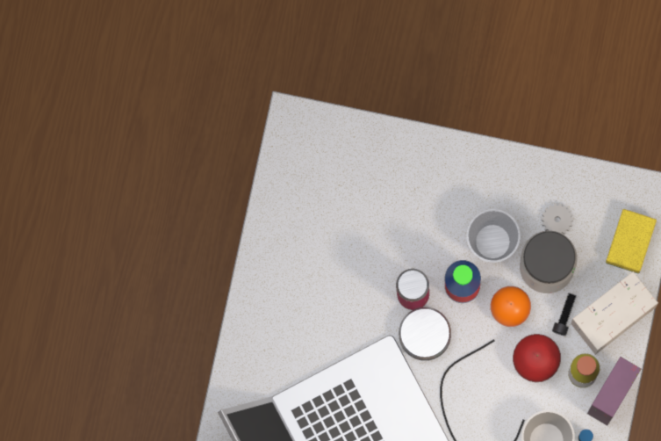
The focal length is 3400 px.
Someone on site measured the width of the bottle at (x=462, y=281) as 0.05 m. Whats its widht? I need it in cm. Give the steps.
True size ≈ 5.0 cm, as given
So the width is 5.0 cm.
